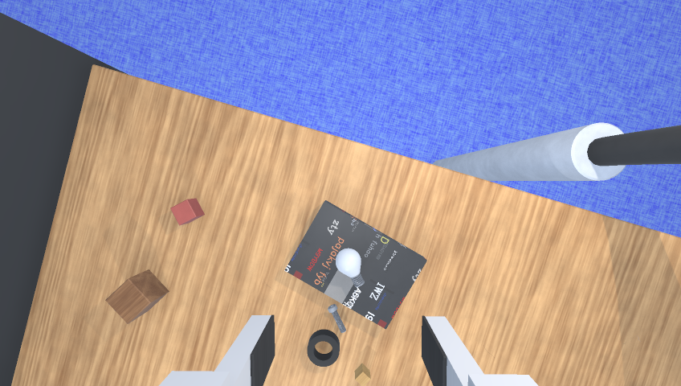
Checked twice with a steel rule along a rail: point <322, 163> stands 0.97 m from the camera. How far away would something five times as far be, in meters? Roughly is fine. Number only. 4.85
